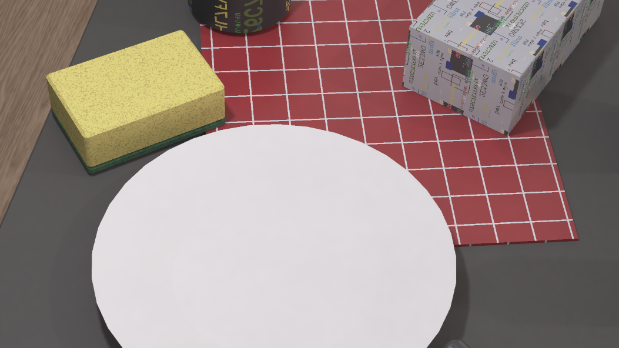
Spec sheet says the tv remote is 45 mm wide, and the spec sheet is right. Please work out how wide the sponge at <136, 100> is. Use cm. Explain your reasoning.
Depth ~ 93.8 cm
Endpoints: (120, 50), (156, 149)
Apparent span = sqrt((156 - 120)**2 + (149 - 50)**2) = 105 px
Focal length ~ 1260 px
Real span = depth * apparent span / focal length = 93.8 * 105 / 1260 = 7.8 cm
